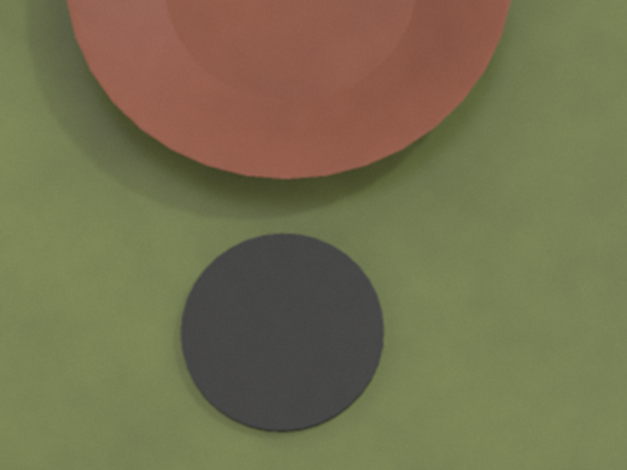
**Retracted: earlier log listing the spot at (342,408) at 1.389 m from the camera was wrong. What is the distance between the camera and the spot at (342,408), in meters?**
1.178 m

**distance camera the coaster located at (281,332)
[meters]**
1.189 m

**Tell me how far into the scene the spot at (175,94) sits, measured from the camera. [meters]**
1.216 m

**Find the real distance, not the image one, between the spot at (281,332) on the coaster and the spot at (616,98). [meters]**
0.196 m

